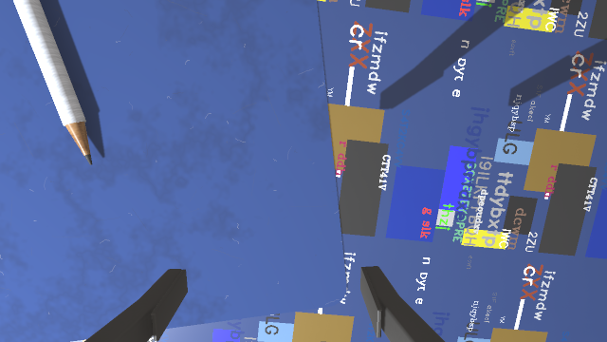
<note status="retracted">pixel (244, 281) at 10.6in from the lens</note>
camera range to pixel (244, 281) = 9in.
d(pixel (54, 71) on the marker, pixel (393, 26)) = 8.4in.
